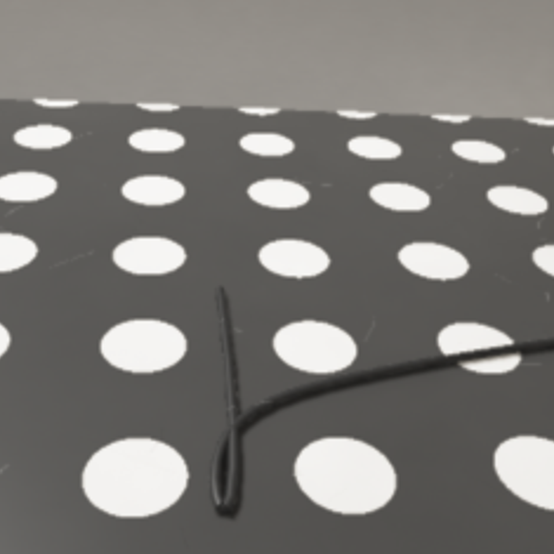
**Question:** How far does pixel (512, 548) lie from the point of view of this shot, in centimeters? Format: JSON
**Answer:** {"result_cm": 21}

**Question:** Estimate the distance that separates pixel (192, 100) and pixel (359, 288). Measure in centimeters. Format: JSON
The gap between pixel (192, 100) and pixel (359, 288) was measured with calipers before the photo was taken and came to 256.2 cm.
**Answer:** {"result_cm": 256.2}

